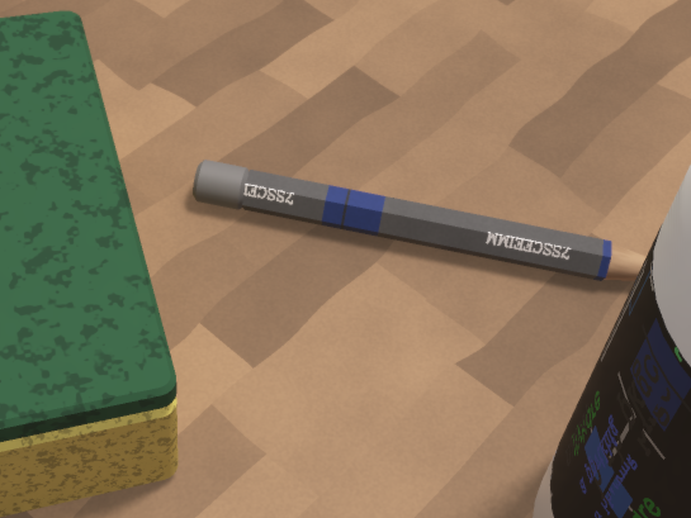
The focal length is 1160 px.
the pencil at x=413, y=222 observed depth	25.8 centimetres
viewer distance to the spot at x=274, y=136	28.2 centimetres
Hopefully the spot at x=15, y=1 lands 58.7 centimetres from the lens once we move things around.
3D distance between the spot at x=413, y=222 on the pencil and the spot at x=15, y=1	12.7 centimetres
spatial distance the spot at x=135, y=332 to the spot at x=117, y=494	3.5 centimetres
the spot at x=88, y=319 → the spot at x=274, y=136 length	9.3 centimetres
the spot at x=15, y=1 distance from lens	30.4 centimetres
